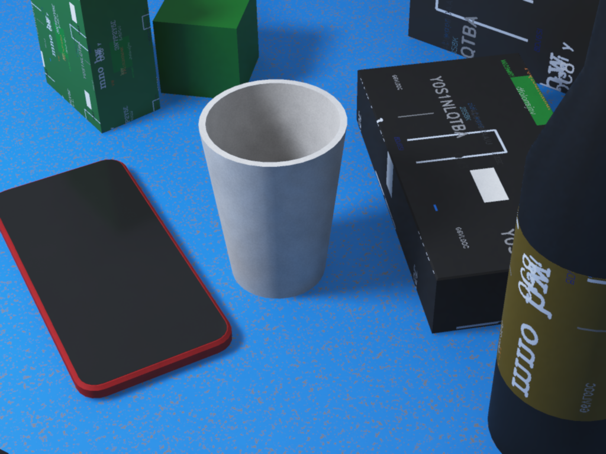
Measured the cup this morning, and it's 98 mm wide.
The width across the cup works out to 98 mm.
